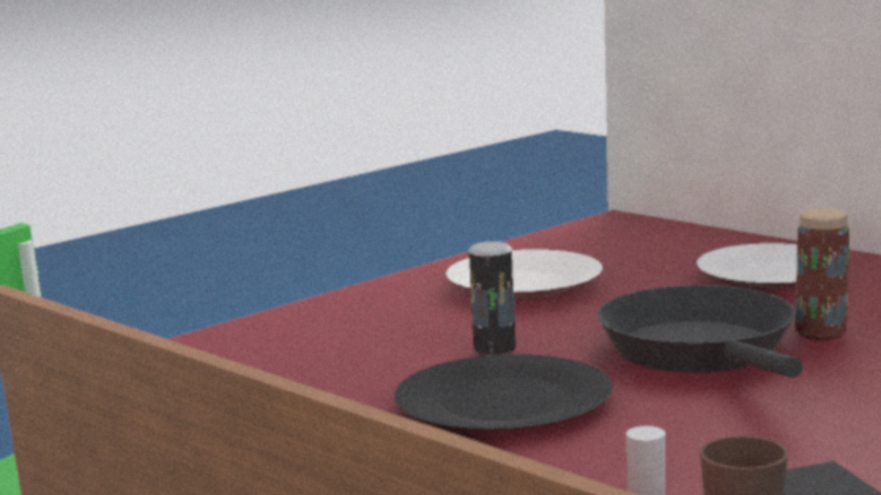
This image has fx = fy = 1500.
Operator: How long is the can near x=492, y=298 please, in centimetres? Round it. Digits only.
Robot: 14
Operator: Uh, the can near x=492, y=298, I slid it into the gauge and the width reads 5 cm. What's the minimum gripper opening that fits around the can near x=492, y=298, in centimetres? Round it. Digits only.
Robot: 5
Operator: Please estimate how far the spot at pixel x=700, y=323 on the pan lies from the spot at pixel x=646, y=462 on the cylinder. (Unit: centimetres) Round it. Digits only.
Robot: 58
